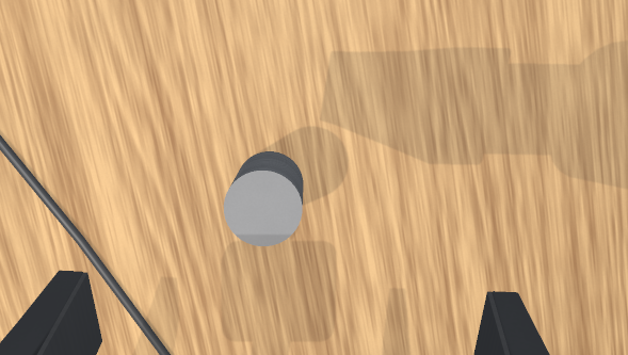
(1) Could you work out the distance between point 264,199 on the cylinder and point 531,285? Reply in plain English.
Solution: Point 264,199 on the cylinder and point 531,285 are 14.4cm apart.
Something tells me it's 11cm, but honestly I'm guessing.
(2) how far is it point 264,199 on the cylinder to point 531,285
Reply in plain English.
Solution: The Euclidean distance from point 264,199 on the cylinder to point 531,285 measures 14.4cm.
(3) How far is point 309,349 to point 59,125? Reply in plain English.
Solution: The distance from point 309,349 to point 59,125 is 16.1cm.
